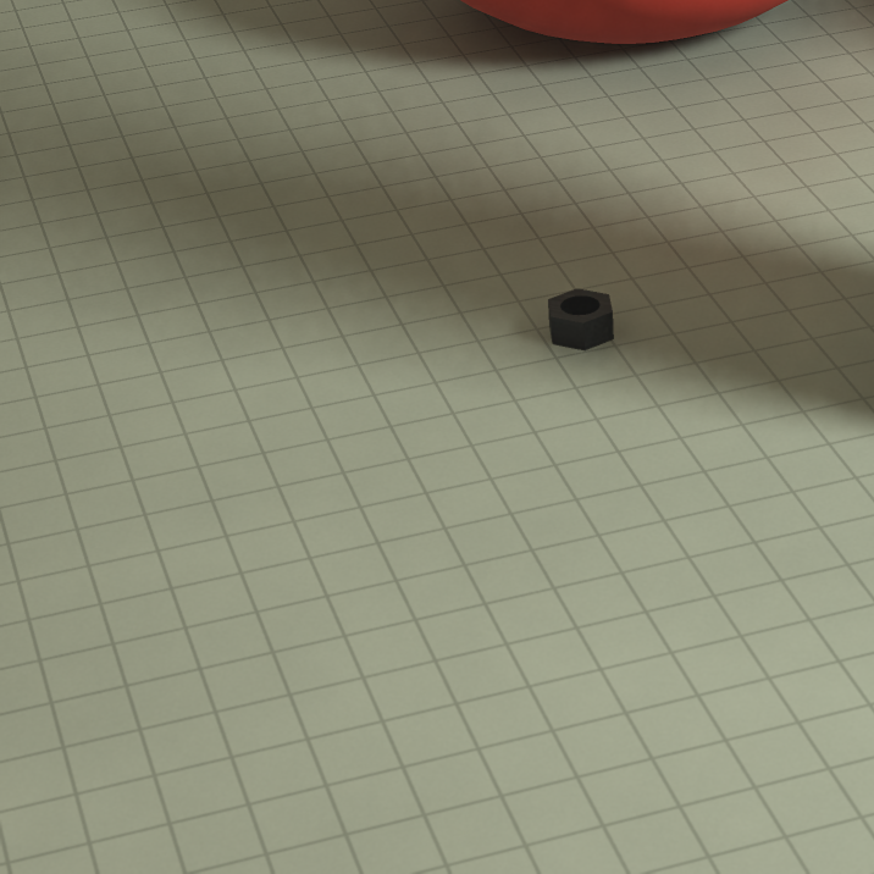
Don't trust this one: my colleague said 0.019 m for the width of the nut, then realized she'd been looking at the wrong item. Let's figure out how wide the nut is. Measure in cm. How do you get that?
Distance from the camera ≈ 54.0 cm
Endpoints: (550, 321), (612, 317)
Span in pixels = √((612 - 550)² + (321 - 317)²) = 62 px
Focal length ≈ 2620 px
Real span = distance from the camera · span in pixels / focal length = 54.0 · 62 / 2620 = 1.3 cm
